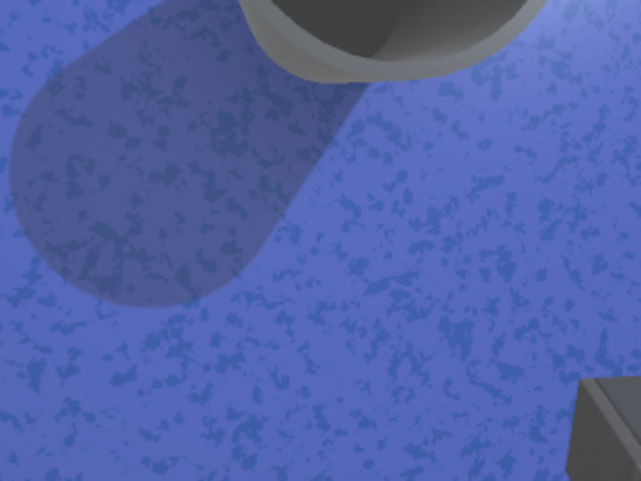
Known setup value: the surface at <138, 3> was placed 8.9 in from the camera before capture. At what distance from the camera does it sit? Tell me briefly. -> The surface at <138, 3> has a depth from the camera of 8.9 in.
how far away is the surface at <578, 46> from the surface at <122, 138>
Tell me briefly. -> From the surface at <122, 138> to the surface at <578, 46> it is 6.5 in.
